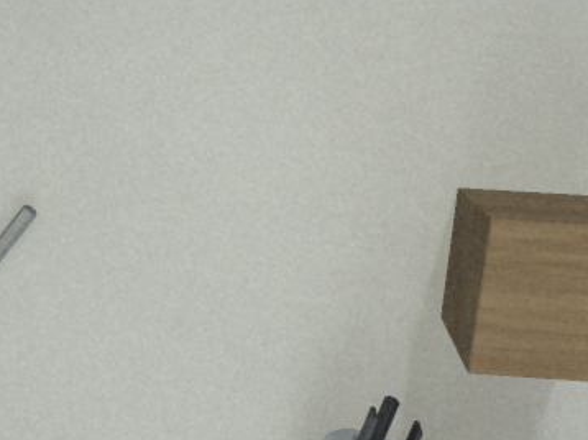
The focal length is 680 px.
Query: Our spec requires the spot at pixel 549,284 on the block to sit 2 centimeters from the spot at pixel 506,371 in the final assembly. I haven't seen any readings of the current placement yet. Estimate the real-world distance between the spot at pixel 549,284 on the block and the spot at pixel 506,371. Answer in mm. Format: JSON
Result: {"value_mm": 23}
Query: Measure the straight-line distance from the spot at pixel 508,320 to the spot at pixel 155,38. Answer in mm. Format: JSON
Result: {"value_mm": 114}
